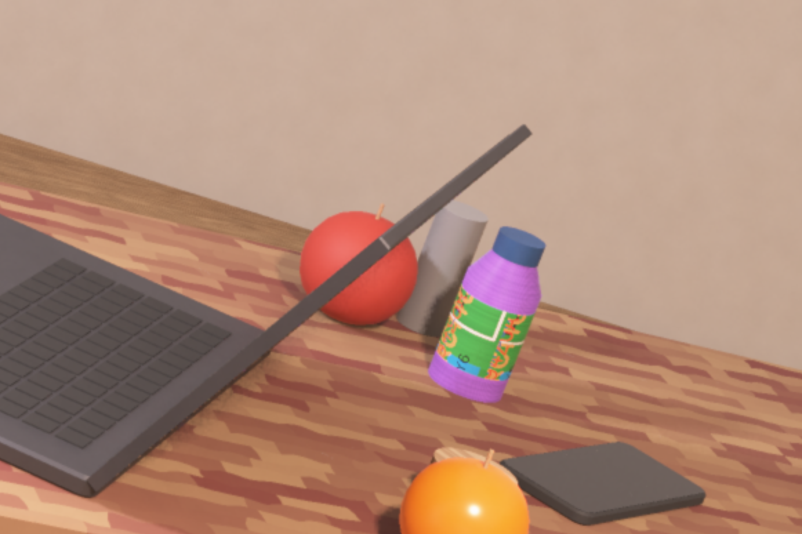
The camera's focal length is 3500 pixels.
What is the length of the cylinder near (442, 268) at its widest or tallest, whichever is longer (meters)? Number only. 0.09
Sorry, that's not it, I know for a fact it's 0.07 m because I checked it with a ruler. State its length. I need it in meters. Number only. 0.07
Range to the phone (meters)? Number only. 1.67
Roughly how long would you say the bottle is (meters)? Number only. 0.09
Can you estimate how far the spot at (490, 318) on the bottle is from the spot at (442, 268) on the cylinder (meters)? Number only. 0.08
